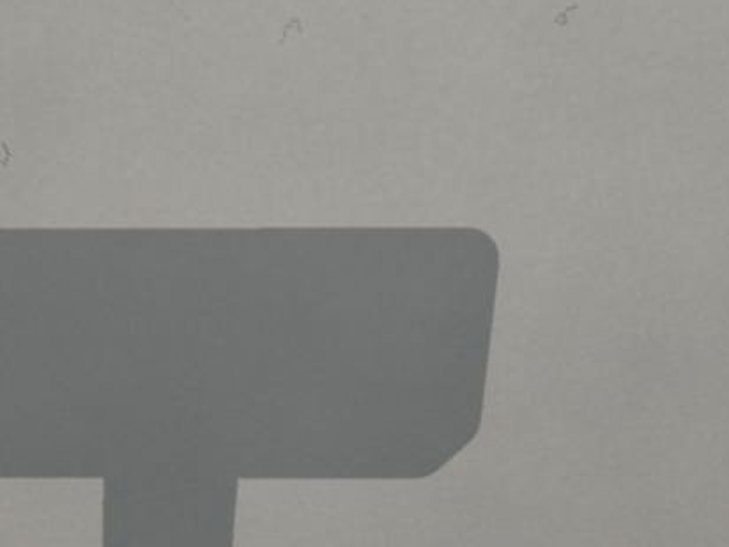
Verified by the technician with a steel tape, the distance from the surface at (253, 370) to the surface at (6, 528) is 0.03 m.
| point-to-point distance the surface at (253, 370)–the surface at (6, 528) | 0.03 m |
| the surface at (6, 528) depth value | 0.08 m |
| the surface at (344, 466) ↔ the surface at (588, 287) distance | 0.03 m |
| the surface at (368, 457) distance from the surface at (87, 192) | 0.03 m |
